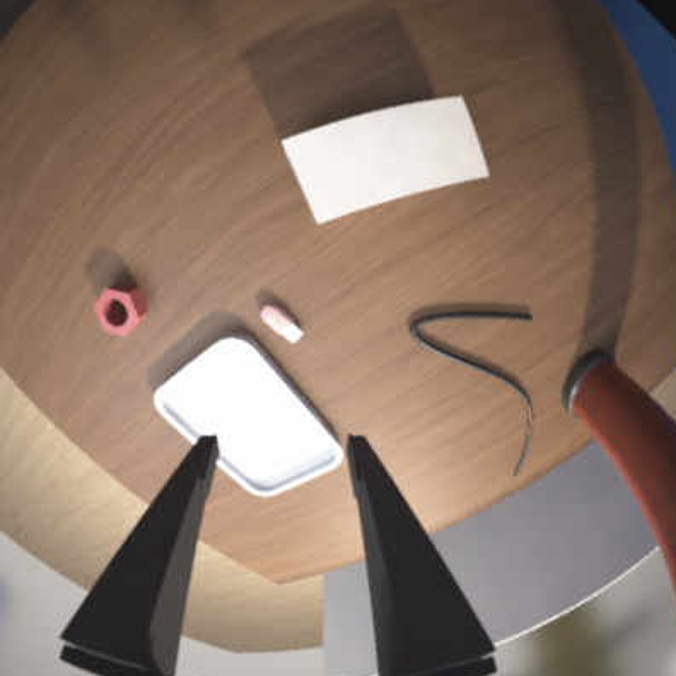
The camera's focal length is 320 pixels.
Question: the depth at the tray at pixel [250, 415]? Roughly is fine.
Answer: 11 inches.

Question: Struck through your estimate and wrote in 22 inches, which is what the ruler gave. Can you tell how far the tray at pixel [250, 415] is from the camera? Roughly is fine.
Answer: 22 inches.

